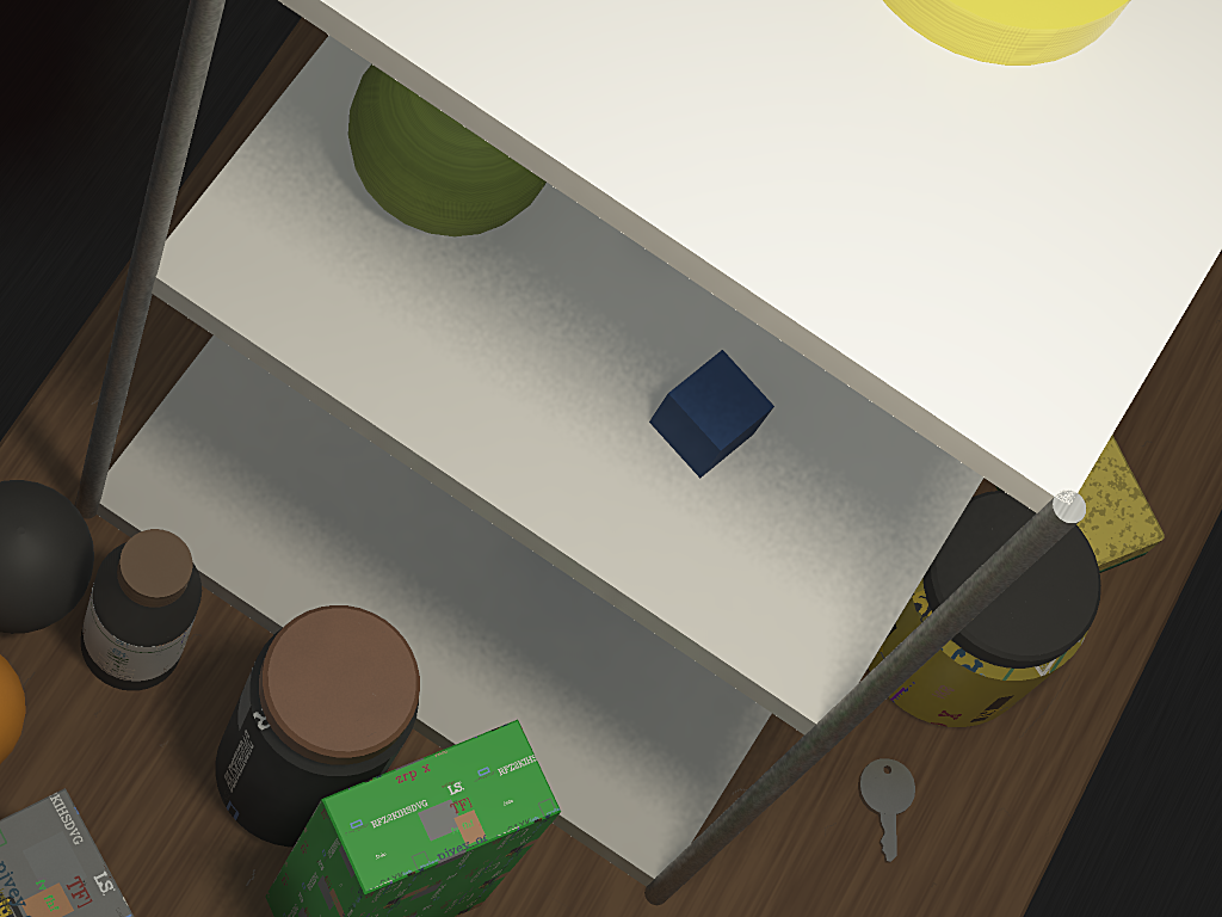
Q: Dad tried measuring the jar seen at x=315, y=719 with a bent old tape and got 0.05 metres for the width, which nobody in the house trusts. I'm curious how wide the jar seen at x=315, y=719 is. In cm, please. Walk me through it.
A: Distance from the camera: about 126.3 cm
Opposite edges: (244, 689), (390, 762)
Size in the image = sqrt((390 - 244)^2 + (762 - 689)^2) = 163 px
Focal length: about 3110 px
True size = distance from the camera * size in the image / focal length = 126.3 * 163 / 3110 = 6.6 cm
